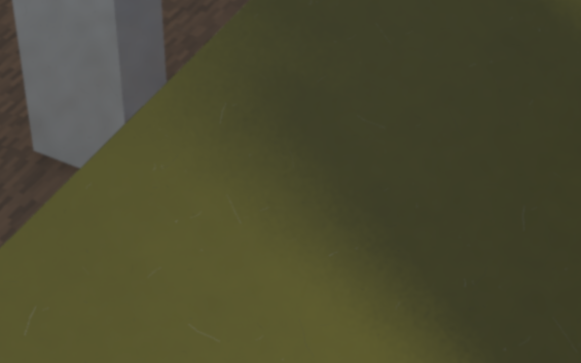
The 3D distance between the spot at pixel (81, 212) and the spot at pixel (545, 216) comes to 0.251 meters.
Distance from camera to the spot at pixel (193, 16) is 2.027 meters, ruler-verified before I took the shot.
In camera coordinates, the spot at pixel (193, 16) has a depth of 2.027 meters.
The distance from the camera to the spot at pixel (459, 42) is 0.805 meters.
